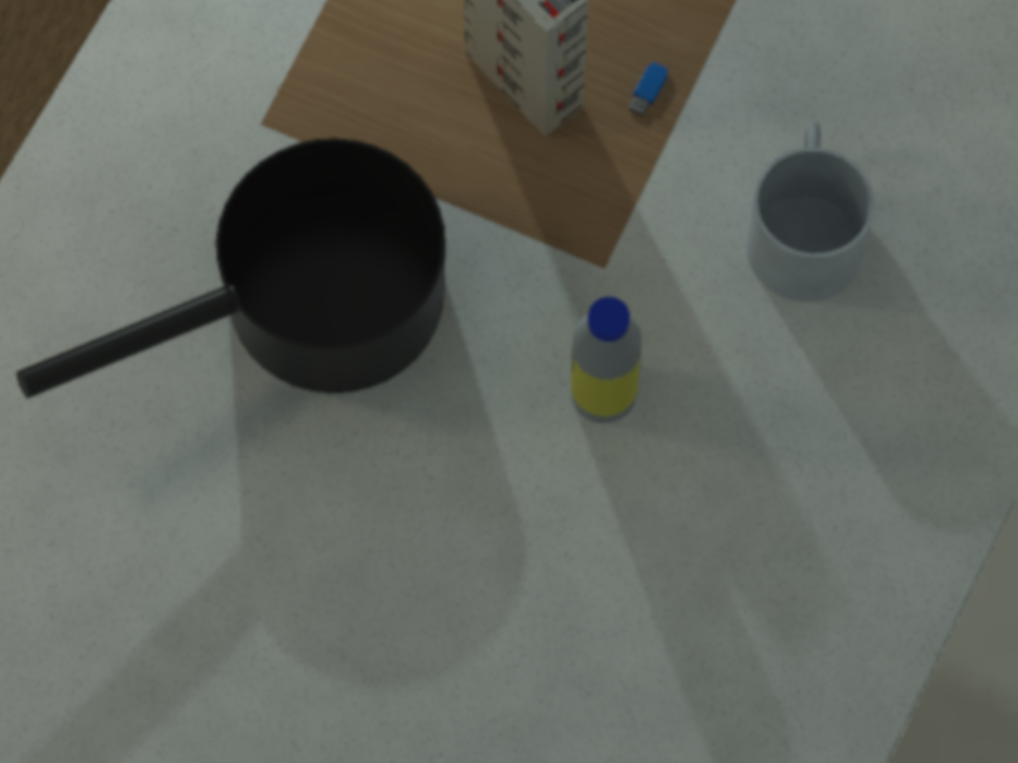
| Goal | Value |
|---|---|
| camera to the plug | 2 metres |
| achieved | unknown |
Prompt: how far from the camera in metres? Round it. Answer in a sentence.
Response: I'd say 2.8 metres.

